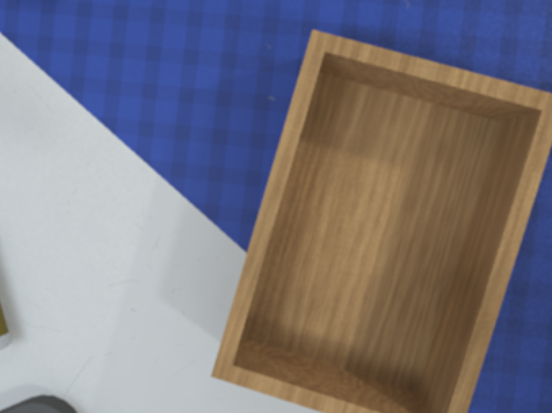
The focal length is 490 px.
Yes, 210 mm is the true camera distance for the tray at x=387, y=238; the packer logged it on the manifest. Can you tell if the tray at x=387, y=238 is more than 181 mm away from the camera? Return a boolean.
true
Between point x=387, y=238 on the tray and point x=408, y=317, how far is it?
Straight line: 34 mm.
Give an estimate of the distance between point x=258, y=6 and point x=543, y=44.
It comes to 119 mm.
